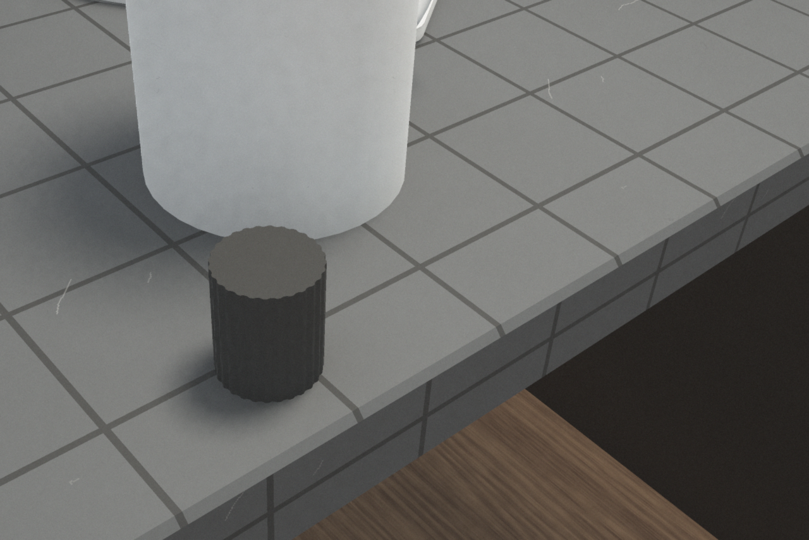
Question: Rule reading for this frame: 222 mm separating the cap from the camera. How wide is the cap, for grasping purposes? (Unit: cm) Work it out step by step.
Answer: Depth ~ 22.2 cm (your figure)
Edges: (211, 314), (325, 314)
Apparent span = 325 - 211 = 114 px
Focal length ~ 1060 px
Actual span = depth * apparent span / focal length = 22.2 * 114 / 1060 = 2.4 cm
